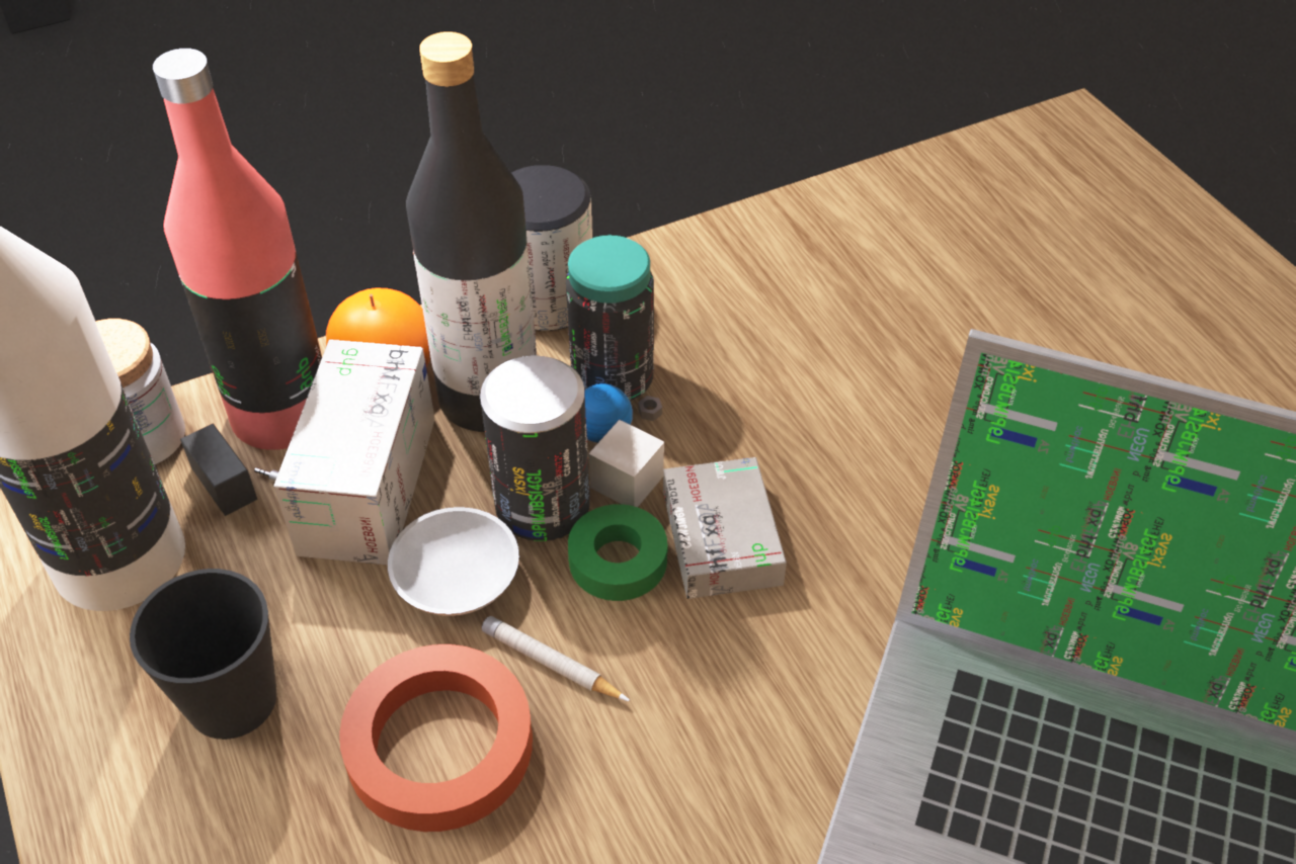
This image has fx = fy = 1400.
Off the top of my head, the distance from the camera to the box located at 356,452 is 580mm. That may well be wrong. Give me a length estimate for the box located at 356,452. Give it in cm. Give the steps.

Distance from the camera ≈ 95.8 cm
Opposite edges: (323, 558), (385, 345)
Span in the image = sqrt((385 - 323)^2 + (558 - 345)^2) = 222 px
Actual span = distance from the camera * span in the image / focal length = 95.8 * 222 / 1400 = 15.2 cm
